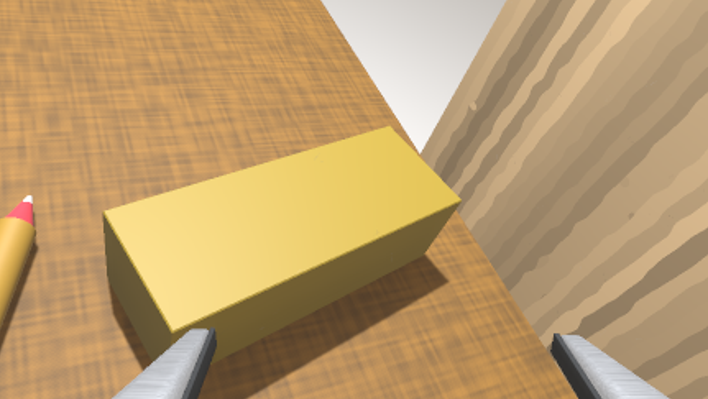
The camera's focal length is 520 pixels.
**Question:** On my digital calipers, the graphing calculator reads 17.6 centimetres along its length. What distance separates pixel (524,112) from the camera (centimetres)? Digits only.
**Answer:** 60.6

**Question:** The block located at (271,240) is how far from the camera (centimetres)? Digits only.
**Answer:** 19.7

